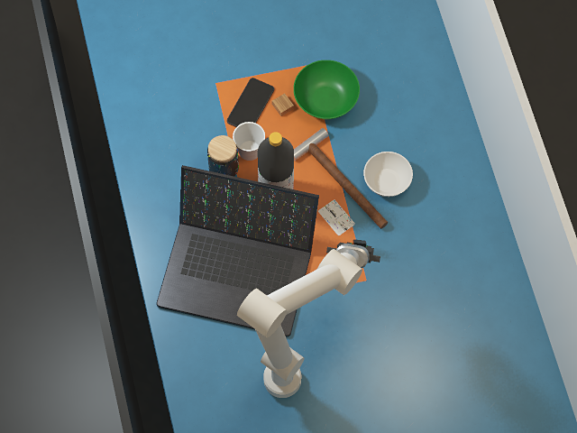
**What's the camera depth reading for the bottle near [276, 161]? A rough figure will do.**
Roughly 12 ft from the viewpoint.

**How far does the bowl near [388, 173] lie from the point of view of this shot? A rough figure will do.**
Estimated at 13 ft.

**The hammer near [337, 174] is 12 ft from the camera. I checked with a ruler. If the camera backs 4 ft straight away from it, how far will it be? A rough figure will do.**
That comes to 16 ft.

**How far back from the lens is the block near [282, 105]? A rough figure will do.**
12 ft from the camera.

